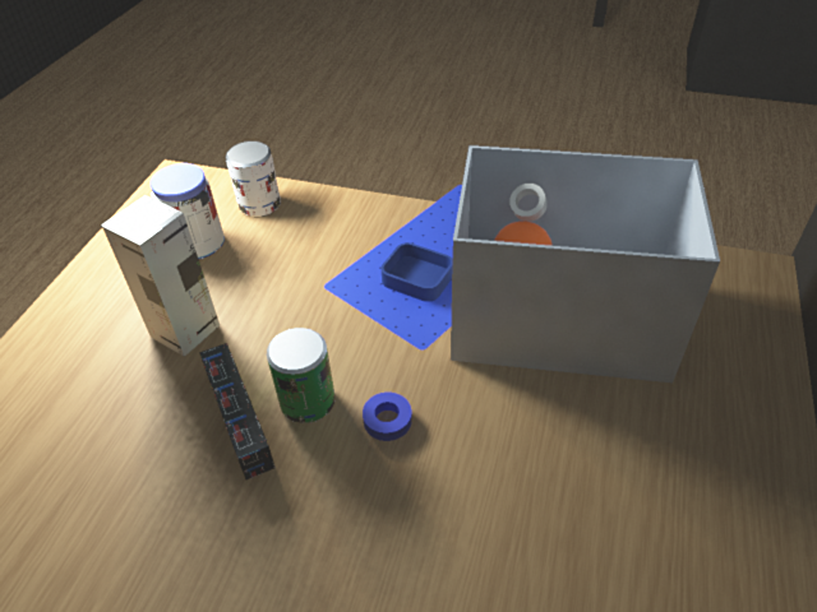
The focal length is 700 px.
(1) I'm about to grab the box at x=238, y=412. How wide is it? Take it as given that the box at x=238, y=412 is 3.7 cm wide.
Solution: Based on your figure, 3.7 cm.
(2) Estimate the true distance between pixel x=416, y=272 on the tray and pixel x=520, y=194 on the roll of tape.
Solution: 23.2 cm
